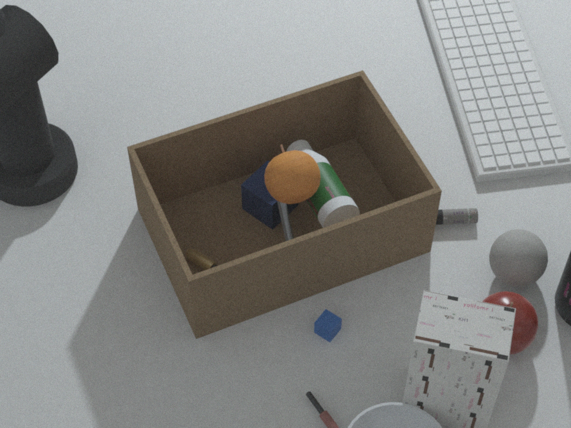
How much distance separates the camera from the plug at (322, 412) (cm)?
~122.1 cm
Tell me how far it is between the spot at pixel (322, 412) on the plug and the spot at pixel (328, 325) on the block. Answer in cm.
~10.2 cm
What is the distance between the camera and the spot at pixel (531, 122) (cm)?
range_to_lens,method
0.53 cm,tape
0.53 cm can't be right. It looks like about 145.5 cm.
